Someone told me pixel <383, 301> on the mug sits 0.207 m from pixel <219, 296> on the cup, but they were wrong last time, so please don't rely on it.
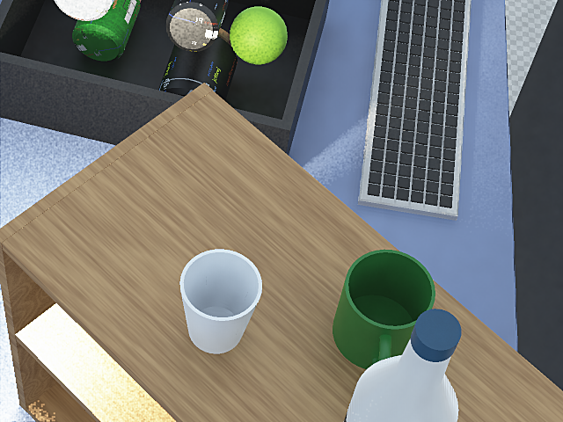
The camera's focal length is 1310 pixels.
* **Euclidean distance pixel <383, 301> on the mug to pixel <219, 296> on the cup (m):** 0.152
